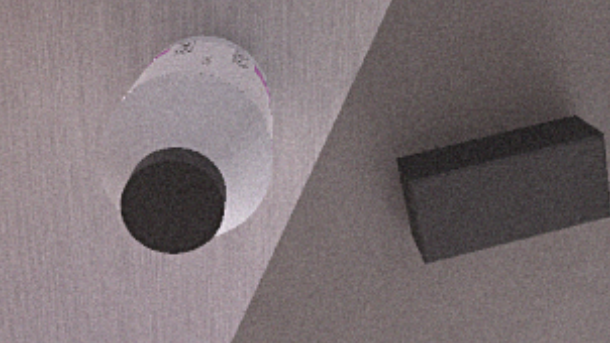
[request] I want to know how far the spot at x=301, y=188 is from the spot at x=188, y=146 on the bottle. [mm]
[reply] 141
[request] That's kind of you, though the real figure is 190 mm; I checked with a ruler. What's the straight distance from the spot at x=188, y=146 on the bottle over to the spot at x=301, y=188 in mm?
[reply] 190
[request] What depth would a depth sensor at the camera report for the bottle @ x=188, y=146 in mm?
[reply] 318
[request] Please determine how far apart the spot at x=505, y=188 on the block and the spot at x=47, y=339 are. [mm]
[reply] 329
